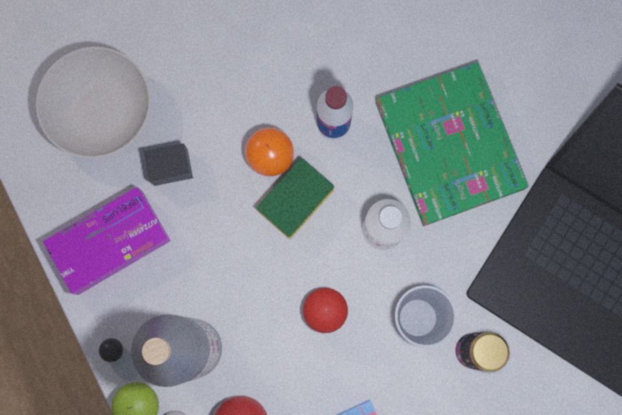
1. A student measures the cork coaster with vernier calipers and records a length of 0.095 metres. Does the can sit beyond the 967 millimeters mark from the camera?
Yes.
